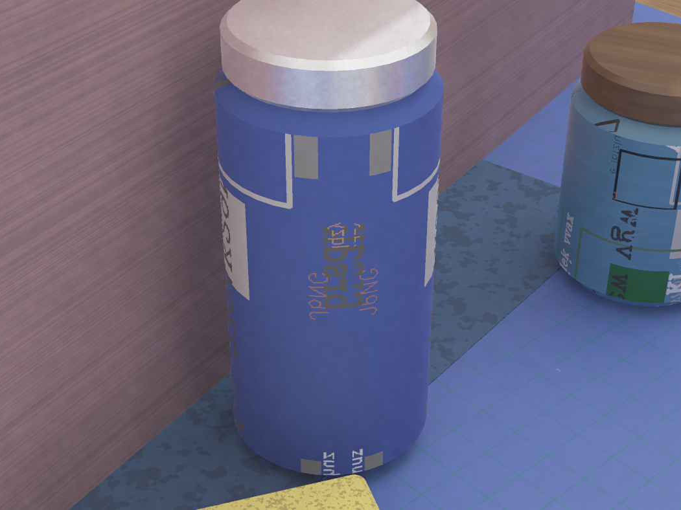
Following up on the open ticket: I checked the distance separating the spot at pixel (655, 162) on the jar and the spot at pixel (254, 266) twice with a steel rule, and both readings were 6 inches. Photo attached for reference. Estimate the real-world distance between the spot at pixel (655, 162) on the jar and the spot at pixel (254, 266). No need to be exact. 6 inches
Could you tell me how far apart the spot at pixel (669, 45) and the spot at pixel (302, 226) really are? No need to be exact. 7 inches
